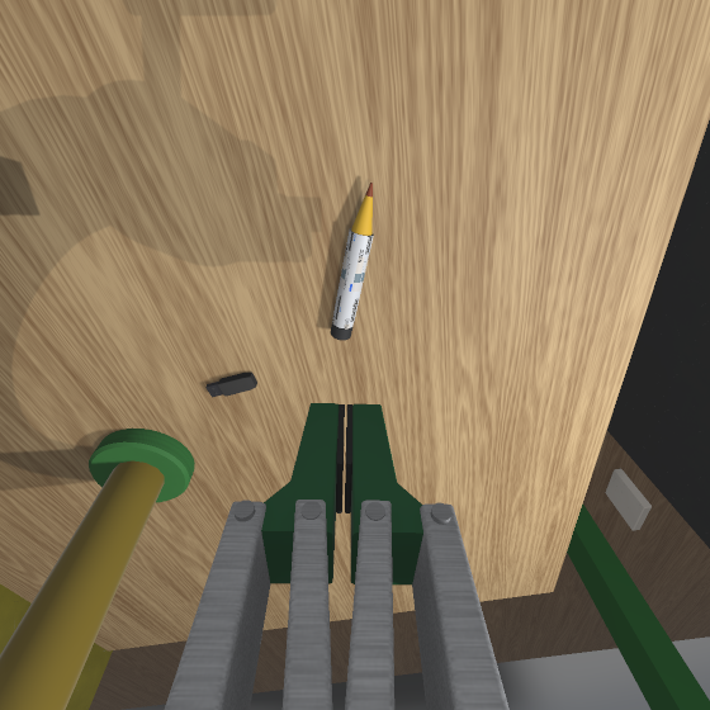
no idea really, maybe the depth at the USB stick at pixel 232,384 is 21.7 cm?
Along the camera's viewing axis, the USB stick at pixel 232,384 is 30 cm out.
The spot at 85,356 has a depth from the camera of 28.7 cm.
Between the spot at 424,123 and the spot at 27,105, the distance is 22.1 cm.
